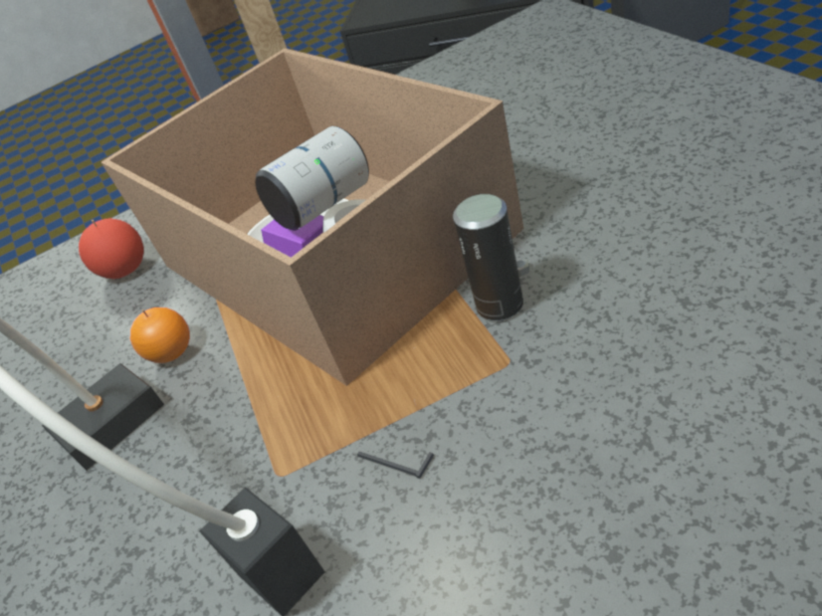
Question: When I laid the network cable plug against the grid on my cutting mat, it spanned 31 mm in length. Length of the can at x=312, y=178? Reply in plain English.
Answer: About 125 mm.

